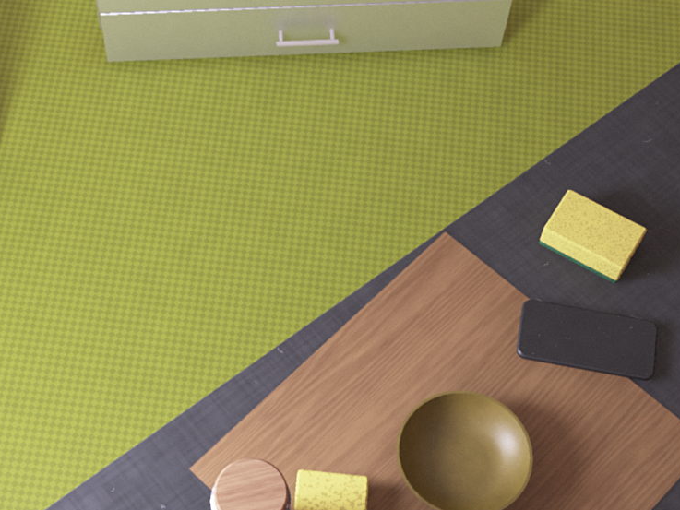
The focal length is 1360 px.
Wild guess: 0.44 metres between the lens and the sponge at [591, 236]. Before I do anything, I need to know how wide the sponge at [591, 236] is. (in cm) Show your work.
Depth ≈ 148.4 cm
Edge pixels: (552, 215), (631, 256)
Size in the image = √((631 − 552)² + (256 − 215)²) = 89 px
Actual size = depth × size in the image / focal length = 148.4 × 89 / 1360 = 9.7 cm
